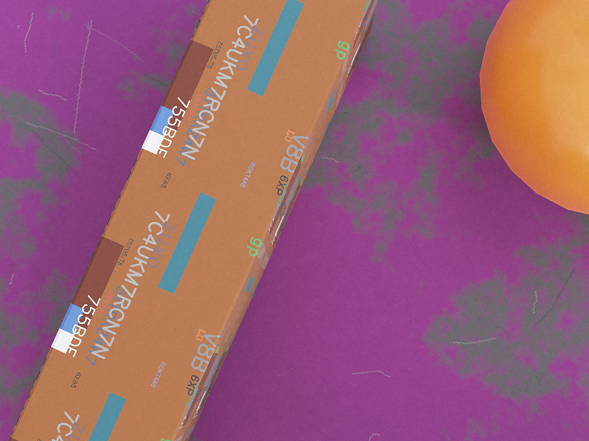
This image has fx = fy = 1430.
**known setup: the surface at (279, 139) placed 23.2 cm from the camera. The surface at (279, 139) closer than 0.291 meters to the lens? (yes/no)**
yes

